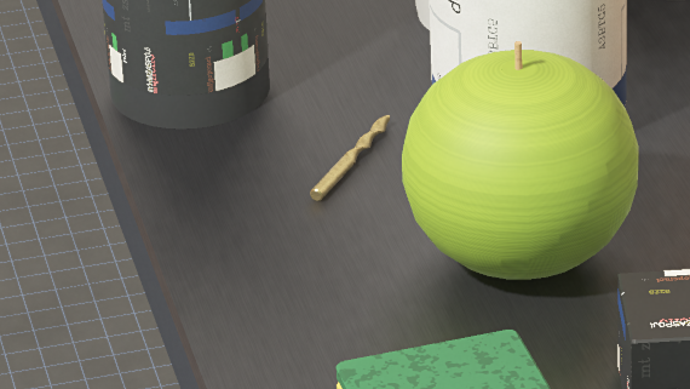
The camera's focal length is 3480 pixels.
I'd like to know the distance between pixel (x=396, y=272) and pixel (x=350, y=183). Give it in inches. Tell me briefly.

Estimated: 2.6 inches.

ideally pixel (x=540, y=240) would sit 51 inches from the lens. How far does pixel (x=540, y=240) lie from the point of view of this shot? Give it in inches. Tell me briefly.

Roughly 47.3 inches.

